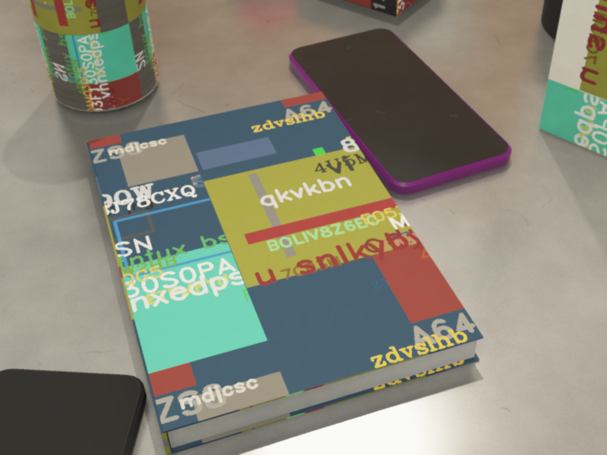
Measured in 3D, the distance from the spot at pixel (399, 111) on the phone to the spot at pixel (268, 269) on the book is 15.6 cm.
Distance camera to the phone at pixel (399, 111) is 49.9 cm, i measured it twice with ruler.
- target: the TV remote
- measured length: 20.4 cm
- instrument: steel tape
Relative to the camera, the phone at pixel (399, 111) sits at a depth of 49.9 cm.
